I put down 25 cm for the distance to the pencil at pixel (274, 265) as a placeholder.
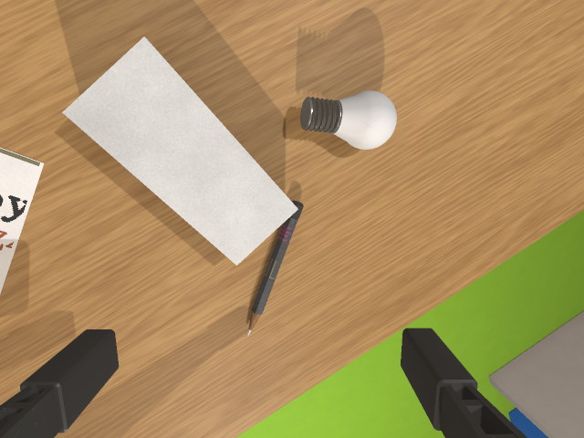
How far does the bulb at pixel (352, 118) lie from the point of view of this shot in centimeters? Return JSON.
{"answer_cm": 16}
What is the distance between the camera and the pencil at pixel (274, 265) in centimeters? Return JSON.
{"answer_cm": 19}
